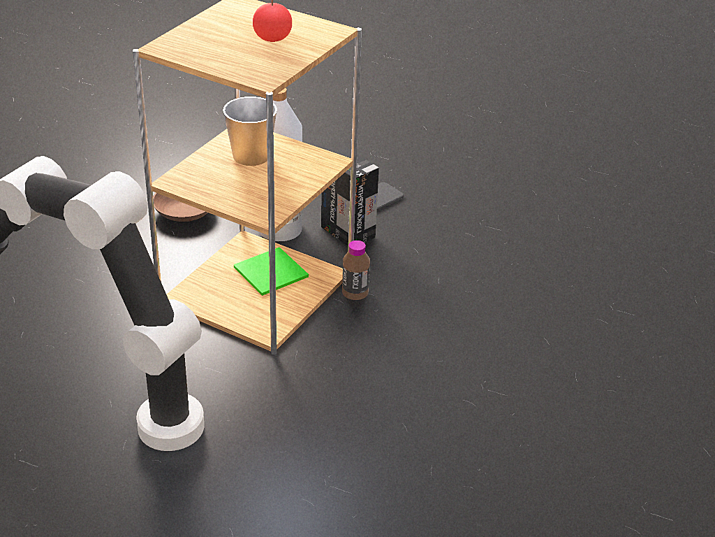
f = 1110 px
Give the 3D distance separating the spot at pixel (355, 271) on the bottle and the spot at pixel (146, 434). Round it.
0.5 m

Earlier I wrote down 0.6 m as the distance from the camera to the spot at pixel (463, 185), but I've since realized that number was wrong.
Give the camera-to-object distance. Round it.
2.4 m

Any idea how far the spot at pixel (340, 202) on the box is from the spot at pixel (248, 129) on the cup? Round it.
0.3 m

